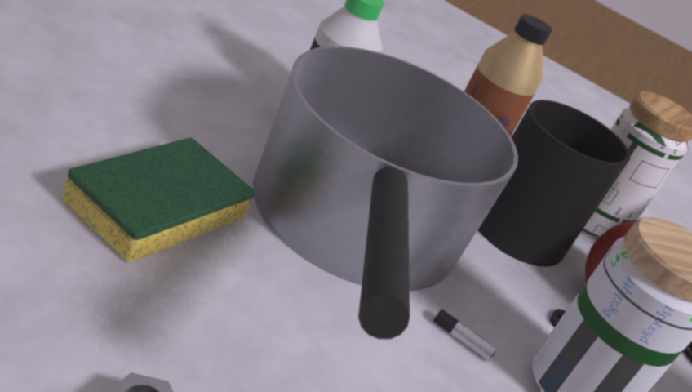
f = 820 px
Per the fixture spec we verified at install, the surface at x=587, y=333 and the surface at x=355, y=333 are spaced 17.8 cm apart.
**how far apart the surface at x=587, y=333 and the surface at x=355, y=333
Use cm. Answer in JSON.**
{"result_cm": 17.8}

